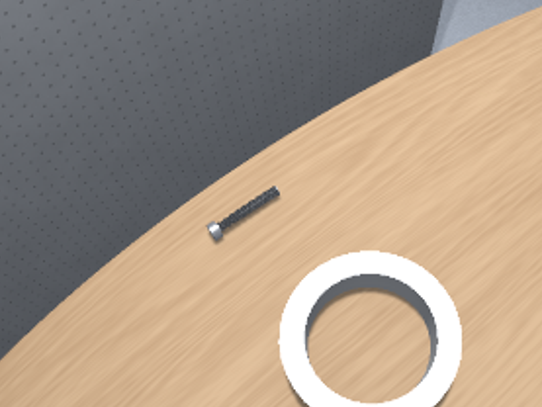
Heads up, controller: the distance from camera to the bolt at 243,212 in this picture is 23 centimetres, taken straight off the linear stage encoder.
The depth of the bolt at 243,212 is 23 centimetres.
